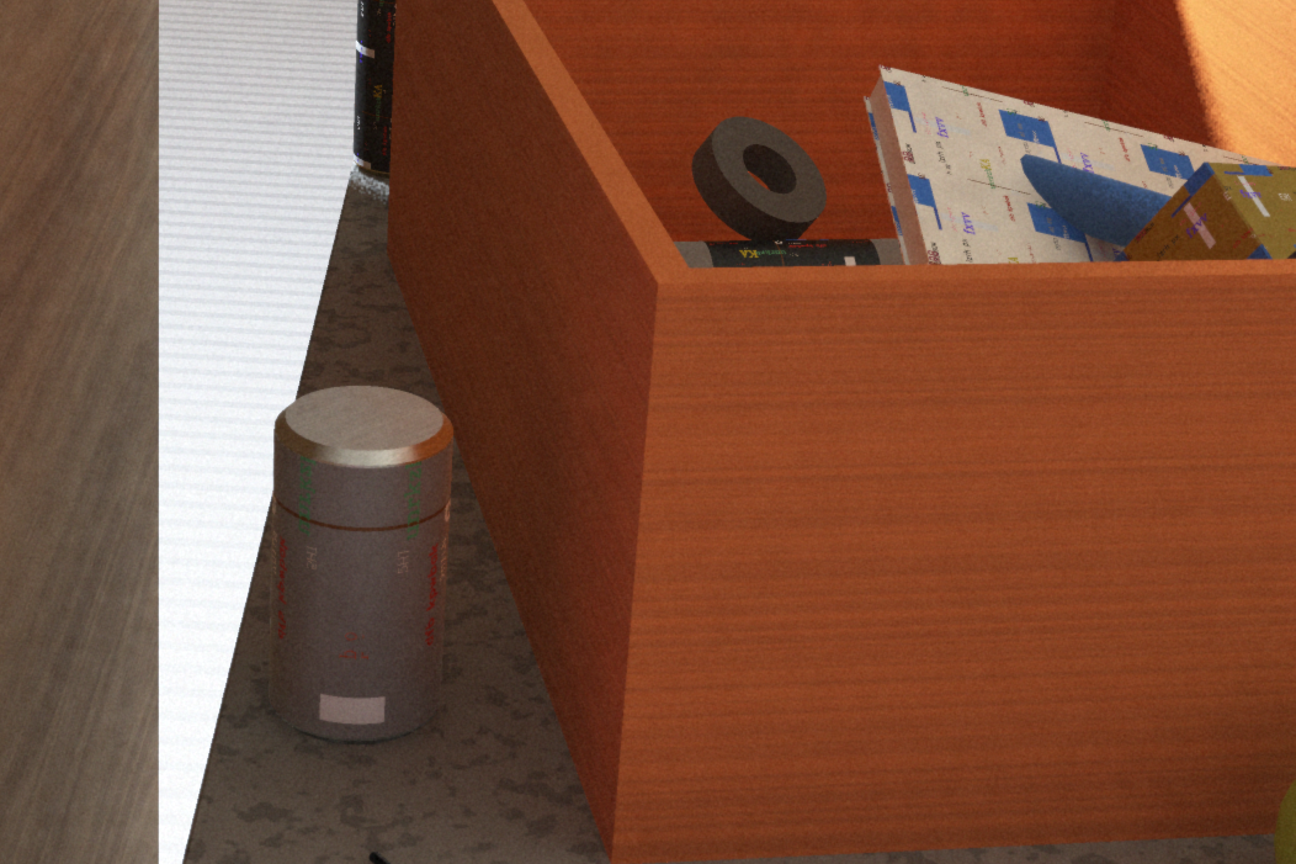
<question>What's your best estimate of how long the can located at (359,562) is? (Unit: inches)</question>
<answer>Around 5 inches long.</answer>
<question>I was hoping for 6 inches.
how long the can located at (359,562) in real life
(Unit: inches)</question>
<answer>Estimated 5 inches.</answer>
